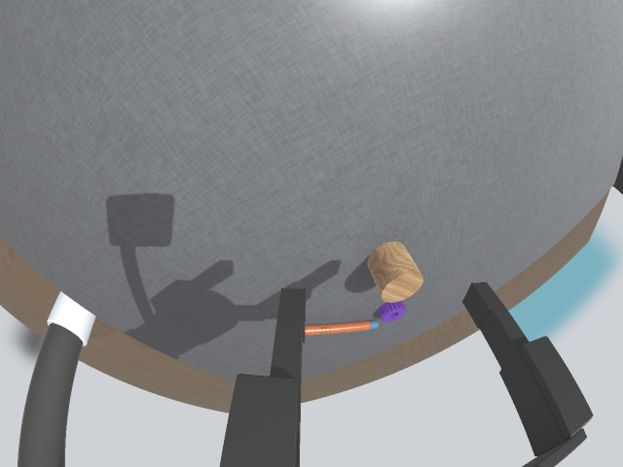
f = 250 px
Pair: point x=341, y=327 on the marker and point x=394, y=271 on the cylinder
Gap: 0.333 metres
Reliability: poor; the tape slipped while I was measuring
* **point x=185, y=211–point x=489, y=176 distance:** 0.305 metres
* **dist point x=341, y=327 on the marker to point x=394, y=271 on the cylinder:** 0.152 metres
